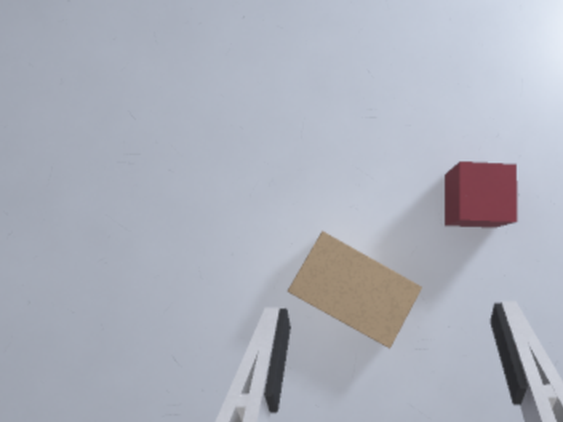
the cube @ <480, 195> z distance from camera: 26.8 centimeters
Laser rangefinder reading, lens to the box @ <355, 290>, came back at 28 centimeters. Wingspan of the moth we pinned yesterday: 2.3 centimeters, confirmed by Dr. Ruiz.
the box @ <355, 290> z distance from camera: 28 centimeters
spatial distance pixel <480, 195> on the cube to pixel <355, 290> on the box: 9.9 centimeters
